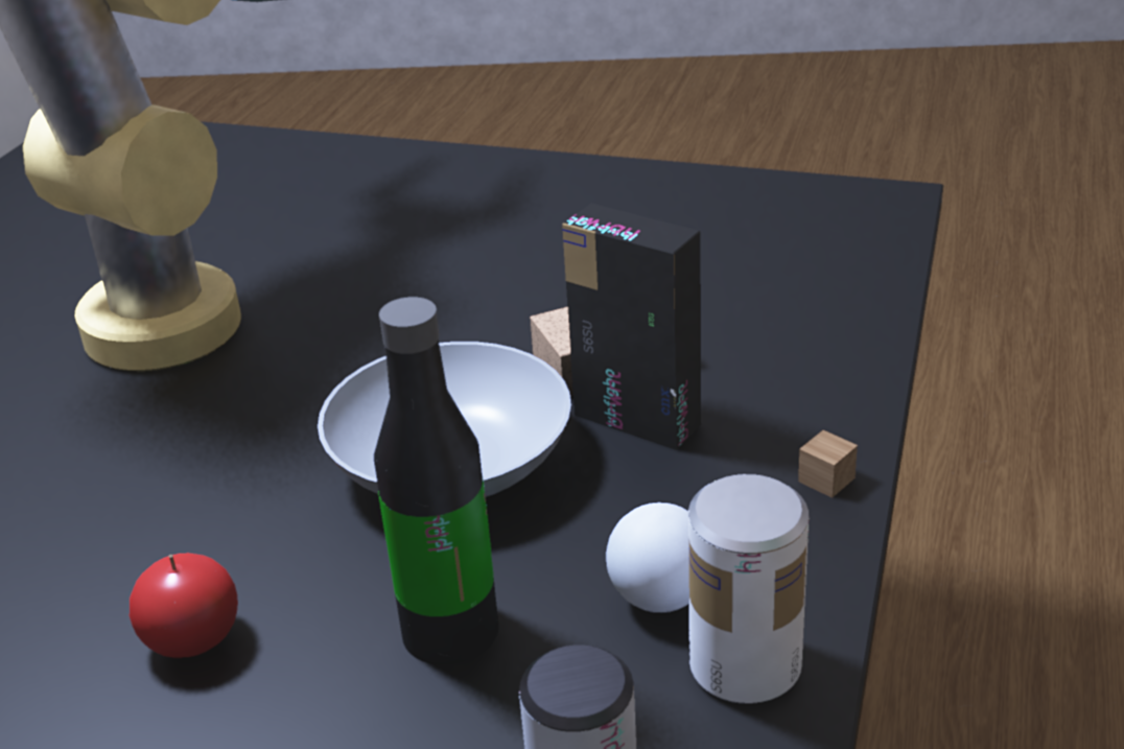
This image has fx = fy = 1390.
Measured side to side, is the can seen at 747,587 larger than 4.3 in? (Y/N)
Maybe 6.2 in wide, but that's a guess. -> N
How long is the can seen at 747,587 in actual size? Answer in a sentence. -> The overall length of the can seen at 747,587 works out to 5.2 in.
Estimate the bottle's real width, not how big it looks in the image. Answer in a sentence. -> For the bottle, the width is 2.3 in.
